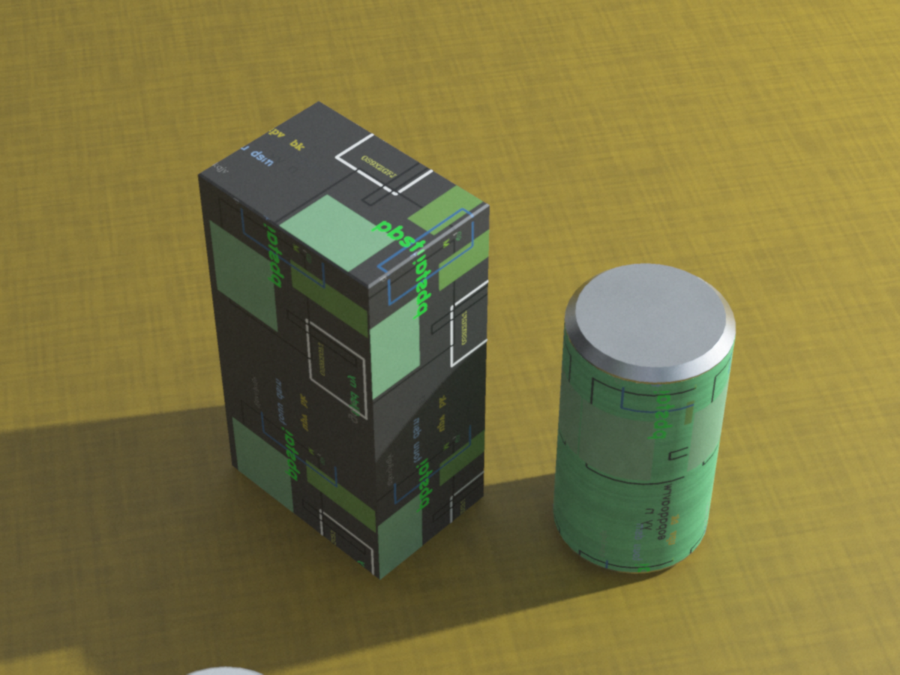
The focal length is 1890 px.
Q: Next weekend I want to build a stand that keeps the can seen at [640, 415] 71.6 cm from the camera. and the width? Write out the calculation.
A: Distance ≈ 75.0 cm
Endpoints: (559, 406), (721, 430)
Size in the image = √((721 - 559)² + (430 - 406)²) = 164 px
Physical size = distance · size in the image / focal length = 75.0 · 164 / 1890 = 6.5 cm
